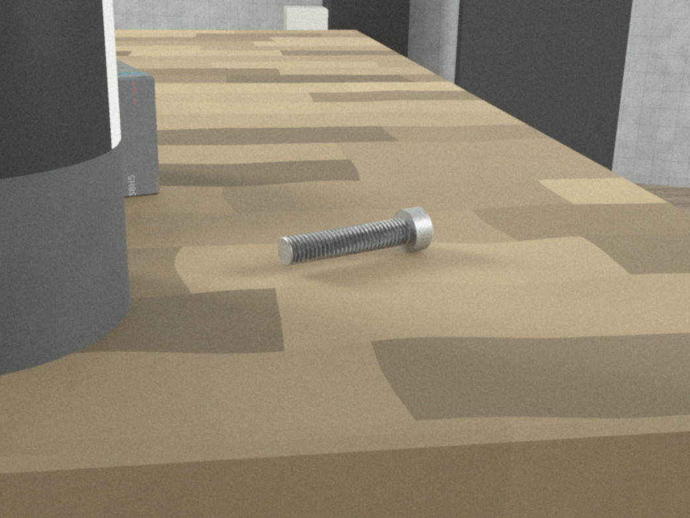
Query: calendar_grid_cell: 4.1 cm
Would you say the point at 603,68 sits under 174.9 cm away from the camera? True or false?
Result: False.
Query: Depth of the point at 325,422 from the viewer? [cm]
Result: 16.6
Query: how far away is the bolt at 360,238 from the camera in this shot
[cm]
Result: 24.5
